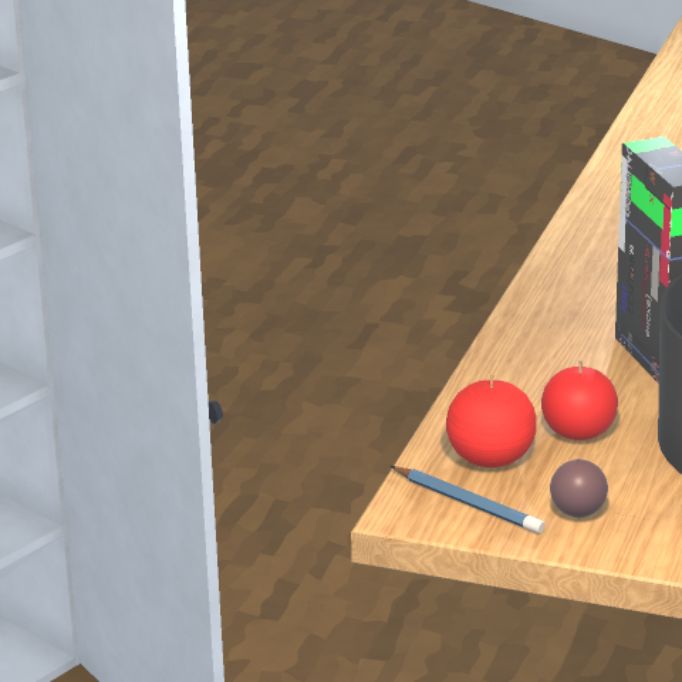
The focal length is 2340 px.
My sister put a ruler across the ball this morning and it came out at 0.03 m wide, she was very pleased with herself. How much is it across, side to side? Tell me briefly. Based on your figure, 0.03 m.
